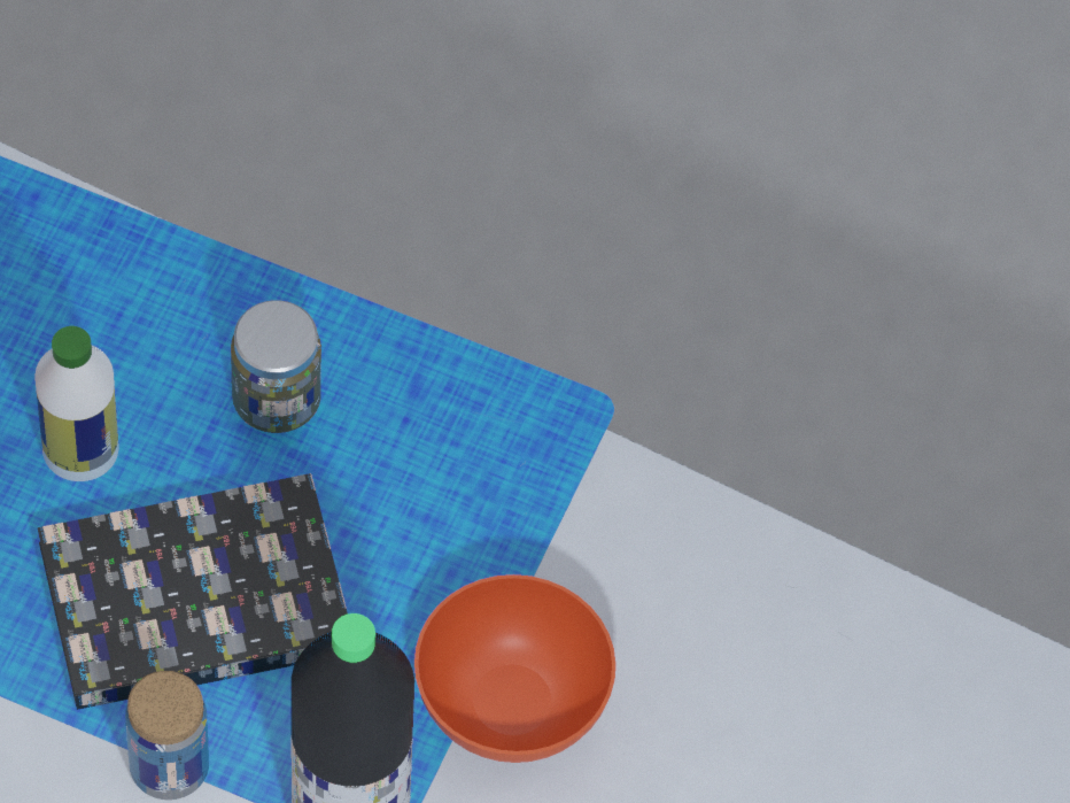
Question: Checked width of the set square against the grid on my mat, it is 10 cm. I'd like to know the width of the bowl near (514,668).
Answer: 15 cm.

